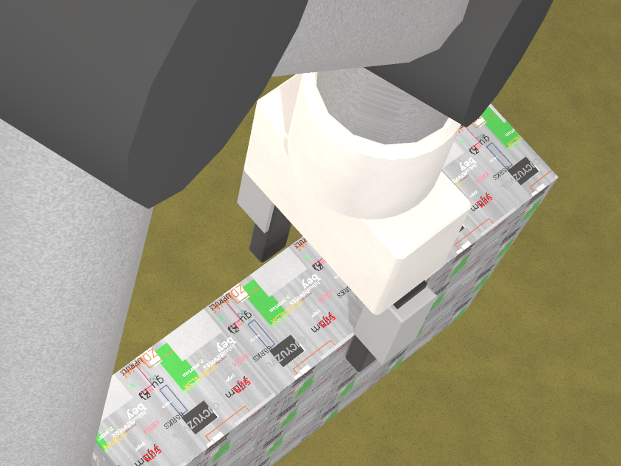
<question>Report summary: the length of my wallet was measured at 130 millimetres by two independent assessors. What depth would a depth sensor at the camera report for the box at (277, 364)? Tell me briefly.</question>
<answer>Approximately 778 millimetres.</answer>
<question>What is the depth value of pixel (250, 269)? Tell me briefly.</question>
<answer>Maybe 2402 millimetres.</answer>
